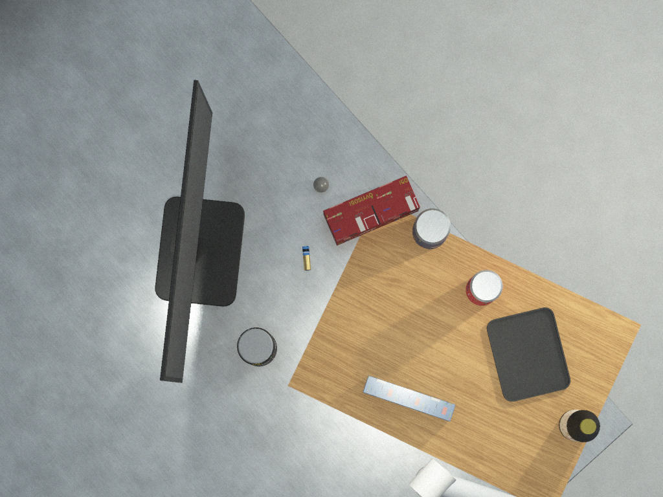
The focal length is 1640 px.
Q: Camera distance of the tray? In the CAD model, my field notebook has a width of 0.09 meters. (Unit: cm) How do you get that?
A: Actual span ≈ 14.4 cm
Edge pixels: (494, 362), (562, 346)
Span in pixels = √((562 - 494)² + (362 - 346)²) = 70 px
Distance from the camera = focal length × actual span / span in pixels = 1640 × 14.4 / 70 = 337.4 cm
